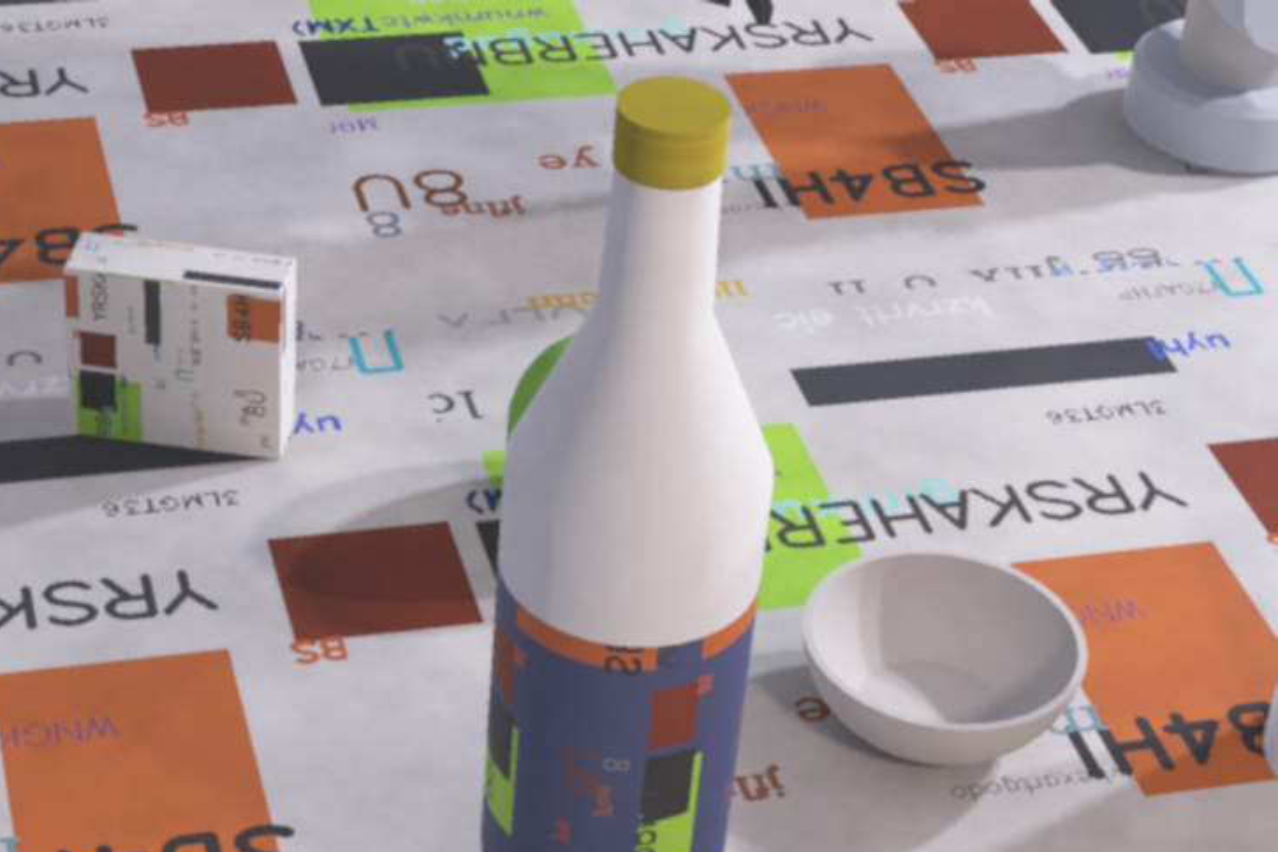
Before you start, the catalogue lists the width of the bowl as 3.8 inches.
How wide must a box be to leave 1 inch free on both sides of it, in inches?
5.8 inches.

